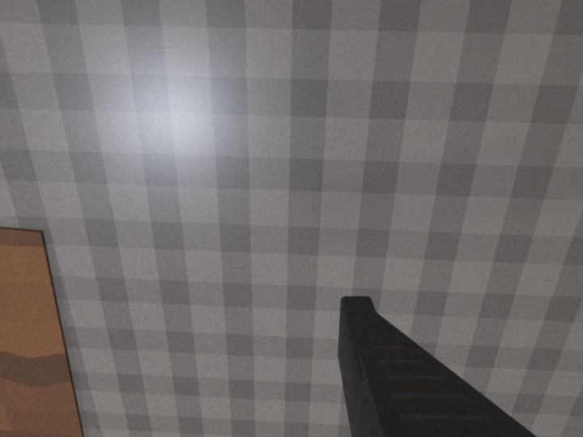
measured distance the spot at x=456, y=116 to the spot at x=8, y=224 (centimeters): 15
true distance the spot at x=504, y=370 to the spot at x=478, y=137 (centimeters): 9
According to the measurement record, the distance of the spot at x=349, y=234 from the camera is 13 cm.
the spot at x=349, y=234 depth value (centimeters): 13
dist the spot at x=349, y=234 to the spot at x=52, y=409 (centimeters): 15
